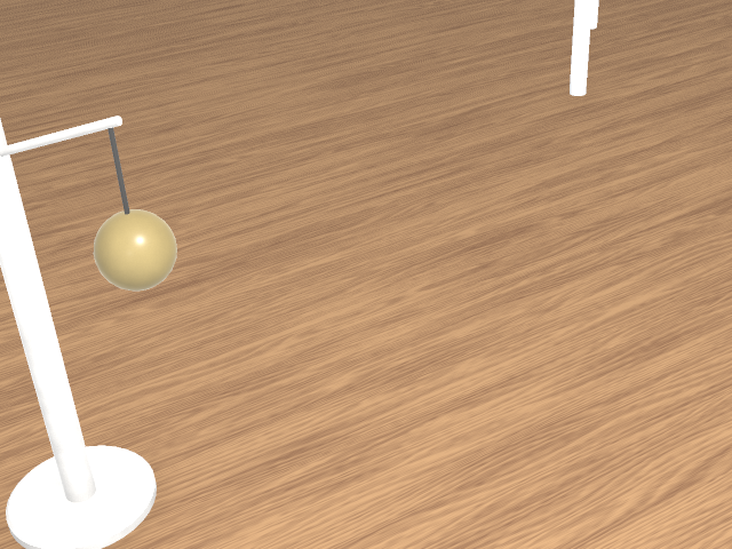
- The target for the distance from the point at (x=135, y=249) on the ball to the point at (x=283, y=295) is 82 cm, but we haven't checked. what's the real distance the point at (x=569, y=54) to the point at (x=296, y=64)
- The distance is about 52 cm.
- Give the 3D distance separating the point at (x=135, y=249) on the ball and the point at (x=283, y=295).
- roughly 50.9 cm
